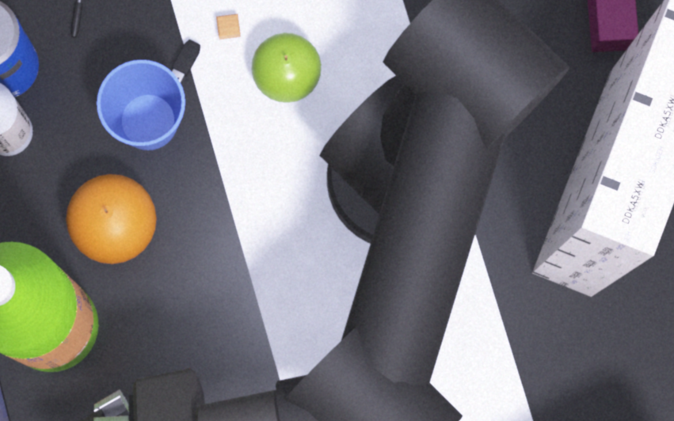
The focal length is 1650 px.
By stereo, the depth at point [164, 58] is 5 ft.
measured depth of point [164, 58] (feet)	5
